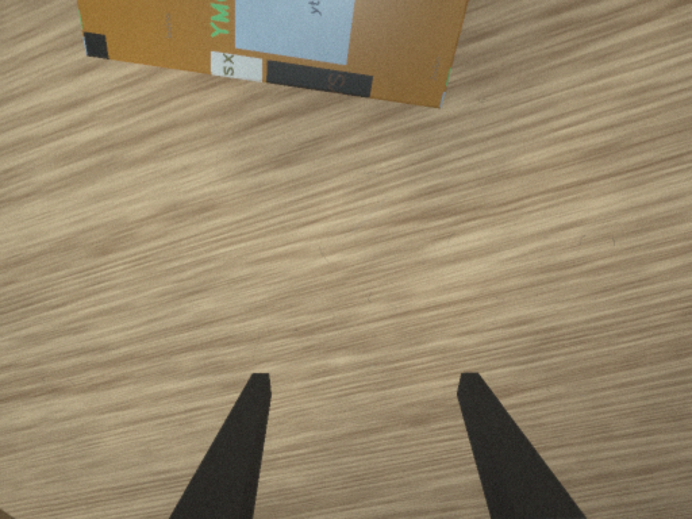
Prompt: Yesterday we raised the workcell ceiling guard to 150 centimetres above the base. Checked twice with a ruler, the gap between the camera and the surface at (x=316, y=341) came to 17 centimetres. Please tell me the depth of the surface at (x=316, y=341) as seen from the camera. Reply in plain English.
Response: According to the information above, 17 centimetres.

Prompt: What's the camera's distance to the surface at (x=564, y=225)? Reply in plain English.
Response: 14.2 centimetres.

